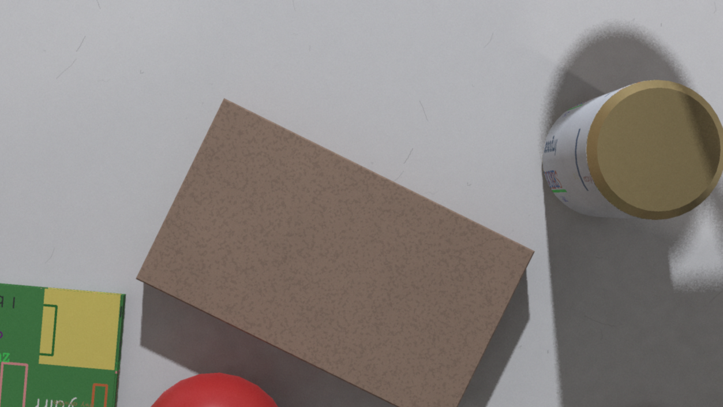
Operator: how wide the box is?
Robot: 0.109 metres
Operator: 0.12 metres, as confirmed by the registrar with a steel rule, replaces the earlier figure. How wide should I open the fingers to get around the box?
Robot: 0.12 metres
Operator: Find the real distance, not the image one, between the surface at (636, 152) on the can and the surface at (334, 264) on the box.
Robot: 0.193 metres
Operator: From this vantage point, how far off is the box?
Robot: 0.732 metres
